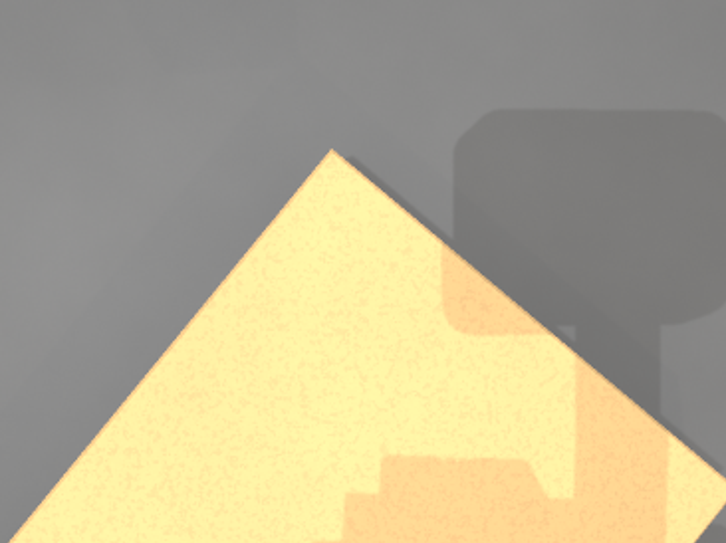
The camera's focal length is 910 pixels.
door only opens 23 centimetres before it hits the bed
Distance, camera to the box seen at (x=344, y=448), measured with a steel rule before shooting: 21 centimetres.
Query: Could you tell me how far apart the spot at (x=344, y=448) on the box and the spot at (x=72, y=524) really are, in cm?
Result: 6
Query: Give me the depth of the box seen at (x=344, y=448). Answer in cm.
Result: 21
